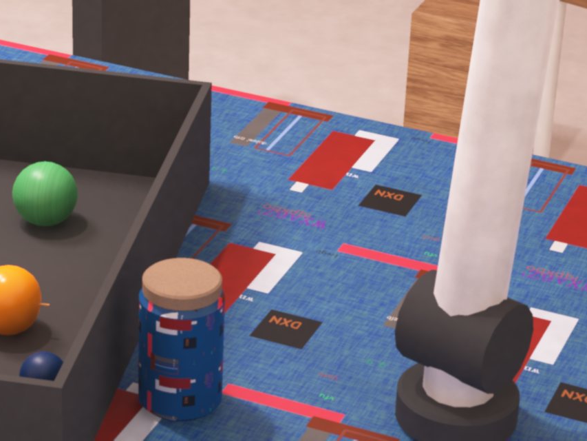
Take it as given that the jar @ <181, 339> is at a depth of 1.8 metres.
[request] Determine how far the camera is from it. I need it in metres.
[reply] 1.8 metres
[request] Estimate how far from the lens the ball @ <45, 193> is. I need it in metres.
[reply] 2.11 metres
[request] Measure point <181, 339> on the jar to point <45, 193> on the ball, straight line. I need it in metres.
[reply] 0.37 metres
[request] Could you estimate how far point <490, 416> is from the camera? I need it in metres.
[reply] 1.81 metres
